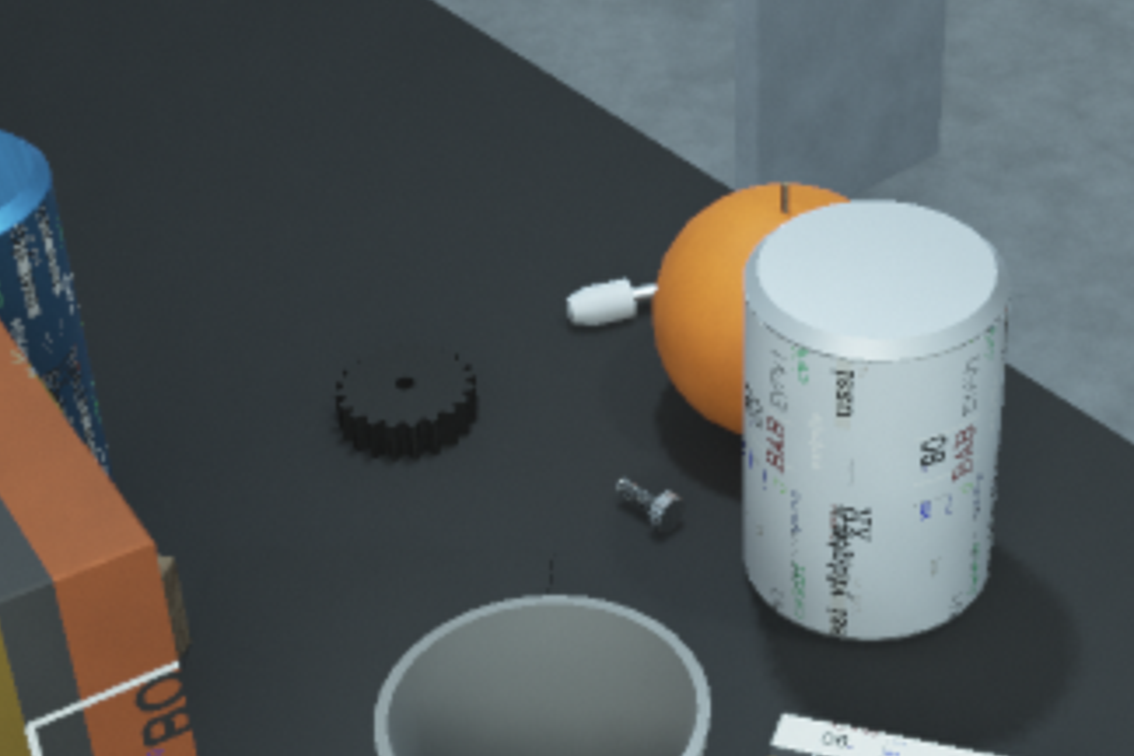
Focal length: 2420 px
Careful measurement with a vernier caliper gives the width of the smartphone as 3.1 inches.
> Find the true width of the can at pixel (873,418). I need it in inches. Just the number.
2.8
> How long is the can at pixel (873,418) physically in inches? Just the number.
4.9
